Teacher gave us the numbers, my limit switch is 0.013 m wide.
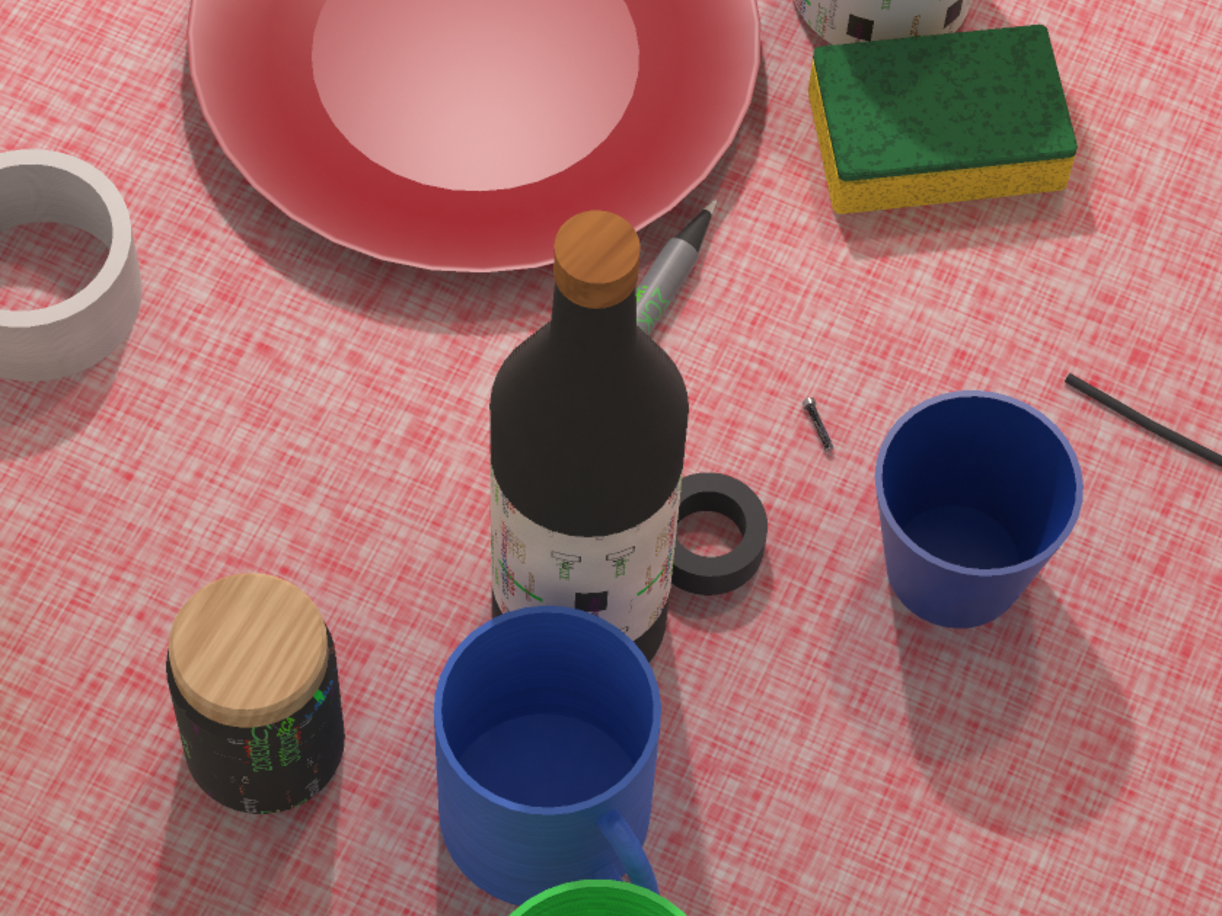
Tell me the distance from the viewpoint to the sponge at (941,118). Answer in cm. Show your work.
True size ≈ 8.0 cm
Opposite edges: (933, 35), (951, 202)
Size in the image = √((951 - 933)² + (202 - 35)²) = 168 px
Focal length ≈ 3160 px
Distance from the camera = focal length · true size / size in the image = 3160 · 8.0 / 168 = 150.5 cm
